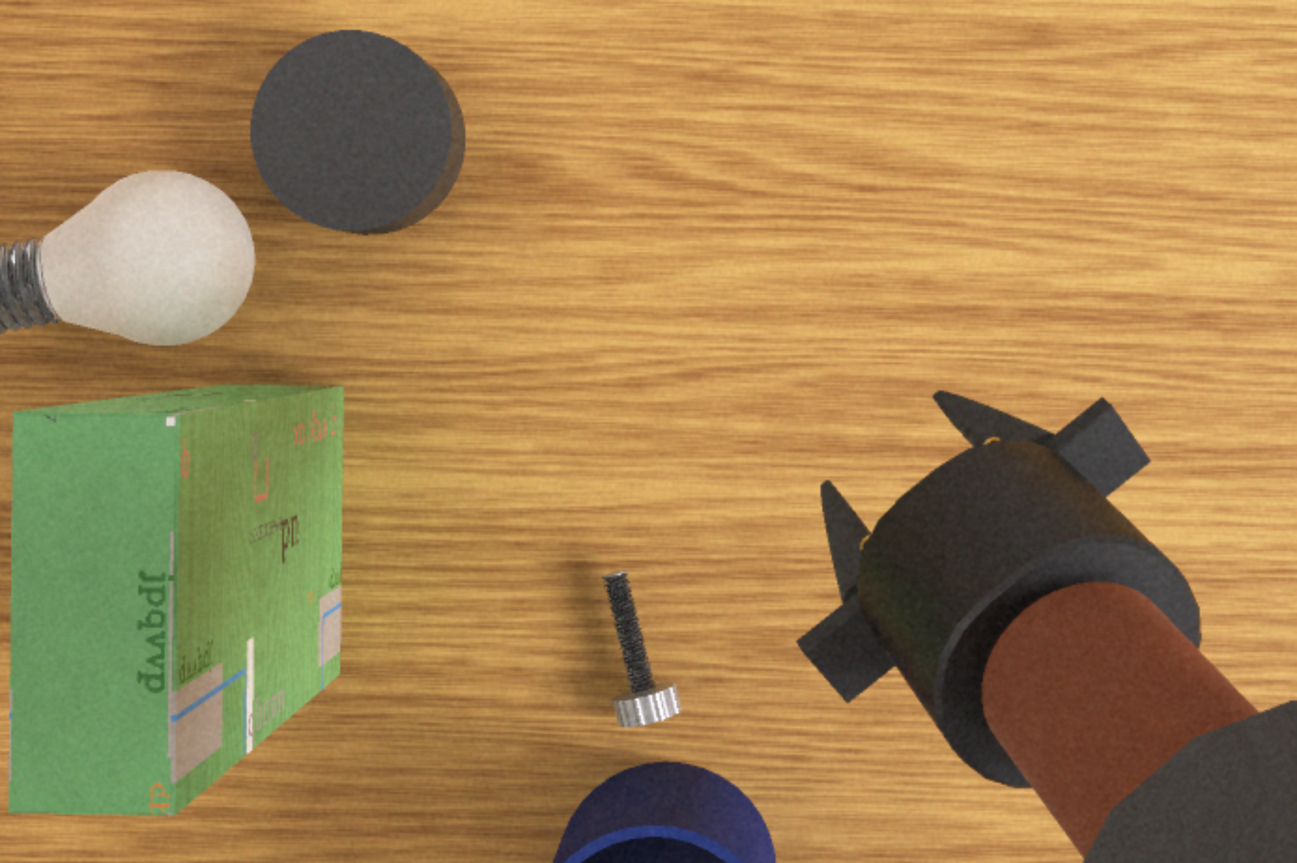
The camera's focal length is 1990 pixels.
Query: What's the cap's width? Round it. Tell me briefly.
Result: 6 centimetres
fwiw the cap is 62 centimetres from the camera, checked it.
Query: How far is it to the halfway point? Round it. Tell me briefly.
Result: That comes to 31 centimetres.
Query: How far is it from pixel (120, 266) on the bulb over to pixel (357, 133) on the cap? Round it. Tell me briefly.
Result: It comes to 8 centimetres.
